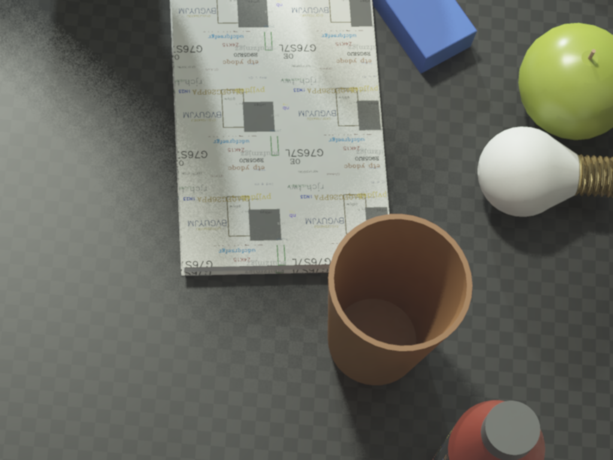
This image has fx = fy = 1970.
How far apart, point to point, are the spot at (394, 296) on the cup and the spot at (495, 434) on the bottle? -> Around 16.6 centimetres.
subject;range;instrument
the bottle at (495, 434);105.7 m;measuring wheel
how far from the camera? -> It looks closer to 105.7 centimetres, so I'd double-check that 105.7 m.
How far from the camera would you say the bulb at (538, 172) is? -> Around 119.7 centimetres.
